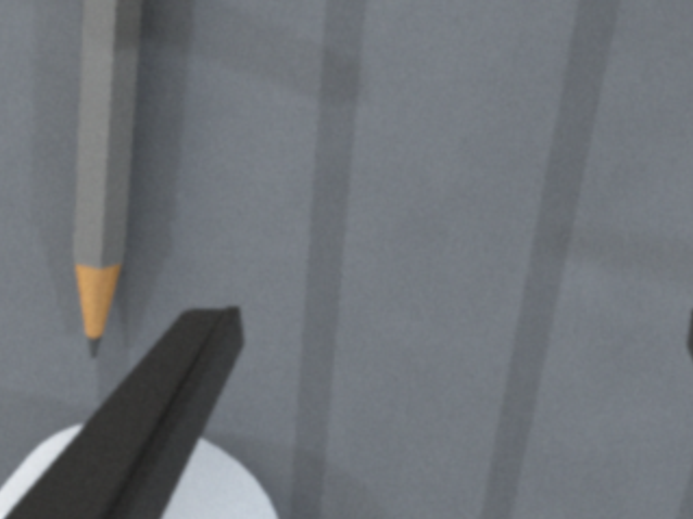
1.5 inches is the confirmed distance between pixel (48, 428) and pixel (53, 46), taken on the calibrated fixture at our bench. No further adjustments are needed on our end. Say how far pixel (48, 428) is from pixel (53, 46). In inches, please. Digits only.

1.5

